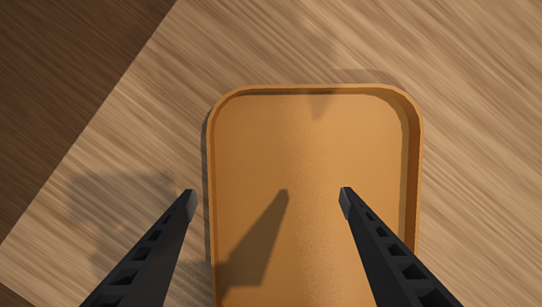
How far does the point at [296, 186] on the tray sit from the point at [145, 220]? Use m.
0.143
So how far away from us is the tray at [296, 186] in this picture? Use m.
0.21
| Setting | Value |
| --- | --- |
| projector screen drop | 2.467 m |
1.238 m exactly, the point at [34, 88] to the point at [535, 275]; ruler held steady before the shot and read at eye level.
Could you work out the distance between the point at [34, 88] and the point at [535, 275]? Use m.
1.238
